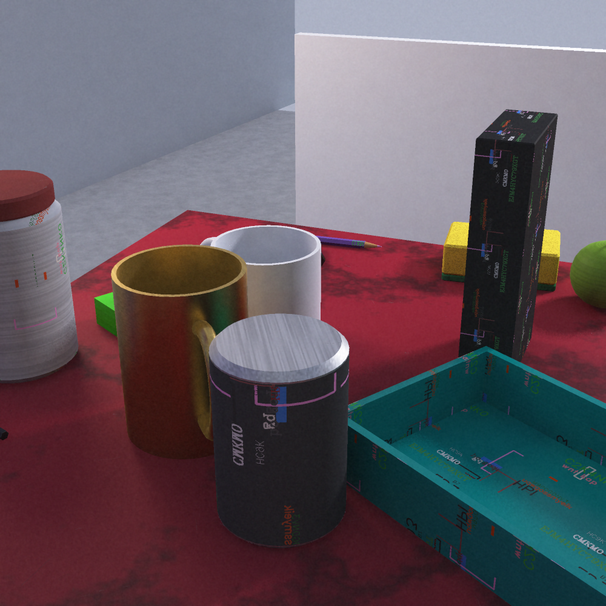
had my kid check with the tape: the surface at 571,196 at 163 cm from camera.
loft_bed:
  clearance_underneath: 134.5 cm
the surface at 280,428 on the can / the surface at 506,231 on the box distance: 32.2 cm.
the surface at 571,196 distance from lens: 163 cm.
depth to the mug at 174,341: 72.9 cm.
